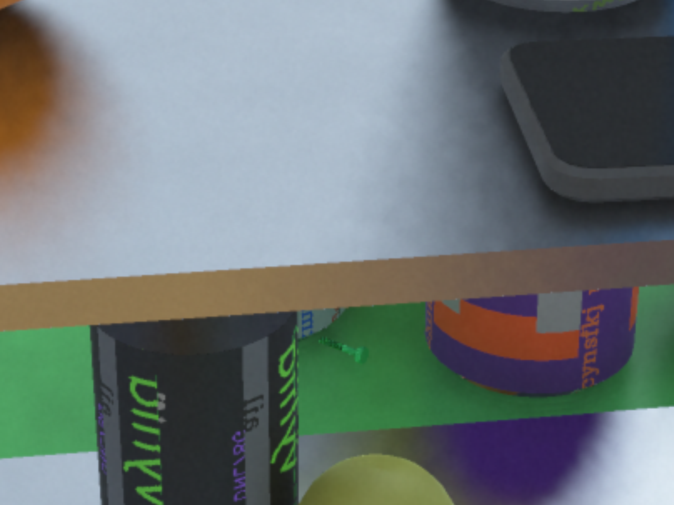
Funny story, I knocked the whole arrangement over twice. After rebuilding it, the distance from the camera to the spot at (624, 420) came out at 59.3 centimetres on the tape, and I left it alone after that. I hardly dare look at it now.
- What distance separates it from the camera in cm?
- 59.3 centimetres
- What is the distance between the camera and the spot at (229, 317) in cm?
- about 46.2 centimetres
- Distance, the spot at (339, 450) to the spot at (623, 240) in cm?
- about 27.7 centimetres
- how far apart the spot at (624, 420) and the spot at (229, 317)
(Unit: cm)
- about 17.9 centimetres
